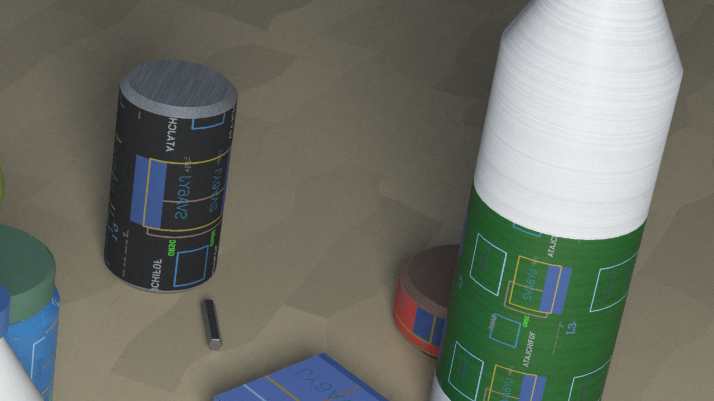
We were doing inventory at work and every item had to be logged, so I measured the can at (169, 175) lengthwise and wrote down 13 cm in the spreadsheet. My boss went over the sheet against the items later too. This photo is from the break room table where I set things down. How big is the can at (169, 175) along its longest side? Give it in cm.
13 cm
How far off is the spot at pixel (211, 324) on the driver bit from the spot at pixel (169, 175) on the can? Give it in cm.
roughly 8 cm
